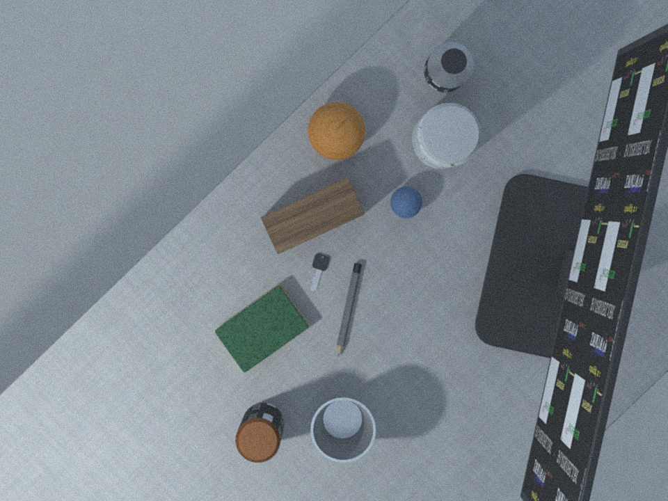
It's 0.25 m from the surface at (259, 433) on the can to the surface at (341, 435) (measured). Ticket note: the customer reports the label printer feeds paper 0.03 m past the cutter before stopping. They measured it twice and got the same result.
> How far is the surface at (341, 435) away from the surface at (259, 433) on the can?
0.25 m
